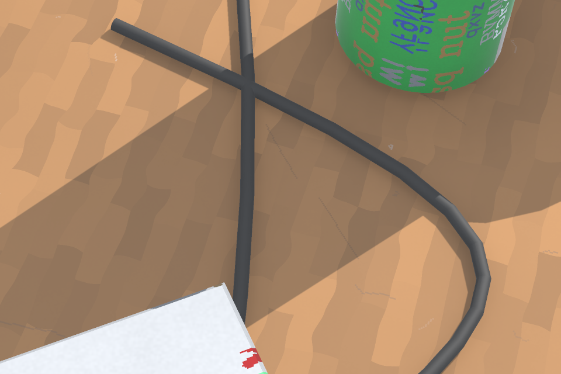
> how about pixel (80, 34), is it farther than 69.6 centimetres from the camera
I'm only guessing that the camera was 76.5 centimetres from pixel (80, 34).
no
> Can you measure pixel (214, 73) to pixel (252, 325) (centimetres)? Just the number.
10.5
